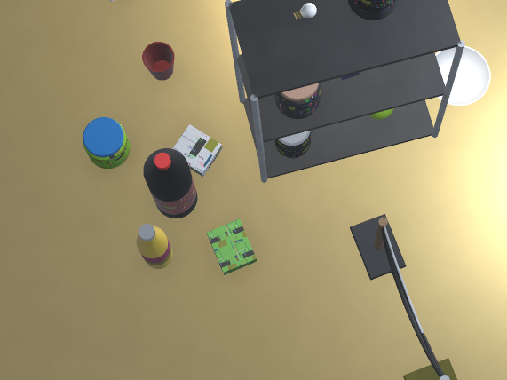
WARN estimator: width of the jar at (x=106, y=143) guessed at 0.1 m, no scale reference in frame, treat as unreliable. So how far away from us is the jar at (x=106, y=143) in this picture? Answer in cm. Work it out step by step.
True span ≈ 8.5 cm
Endpoints: (86, 152), (124, 133)
Apparent span = √((124 − 86)² + (152 − 133)²) = 42 px
Focal length ≈ 1540 px
Distance = focal length × true span / apparent span = 1540 × 8.5 / 42 = 311.7 cm
